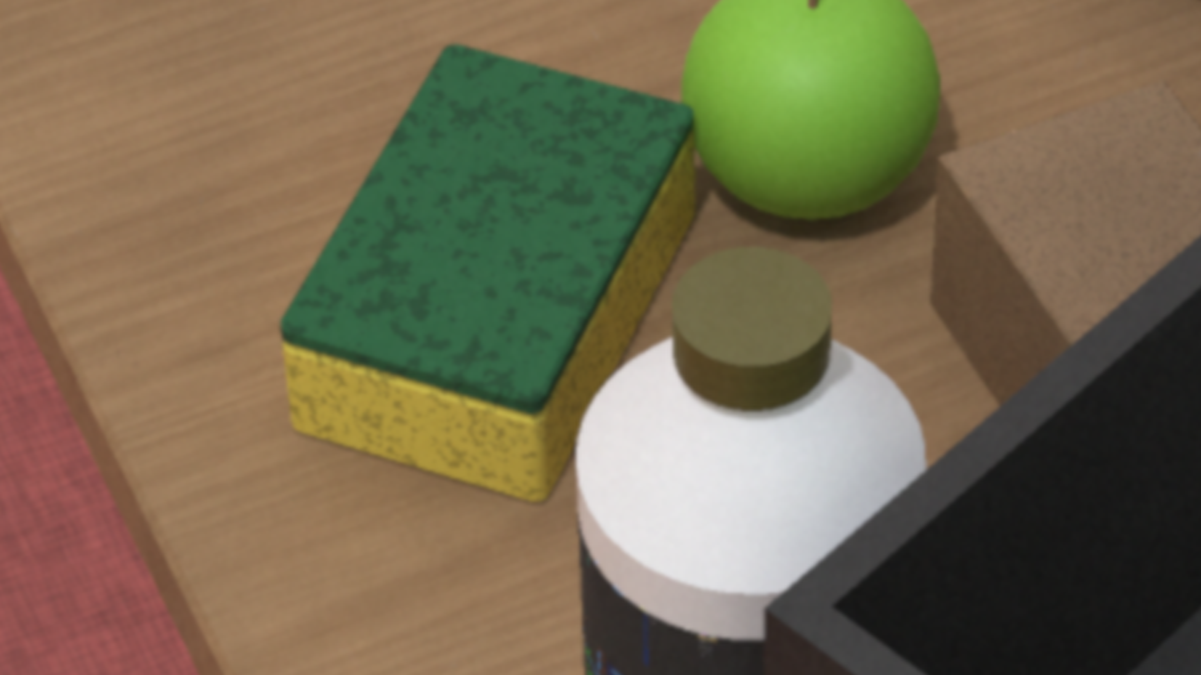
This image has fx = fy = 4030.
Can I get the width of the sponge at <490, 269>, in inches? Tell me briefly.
2.8 inches wide.
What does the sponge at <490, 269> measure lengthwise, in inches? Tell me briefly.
Estimated 4.1 inches.
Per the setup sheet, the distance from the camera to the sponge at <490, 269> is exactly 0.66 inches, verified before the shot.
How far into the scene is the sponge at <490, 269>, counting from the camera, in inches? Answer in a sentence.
I think there's been a mix-up: it looks like 35.7 inches, not 0.66 inches.
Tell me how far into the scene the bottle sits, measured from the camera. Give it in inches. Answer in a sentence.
It's 29.9 inches away.
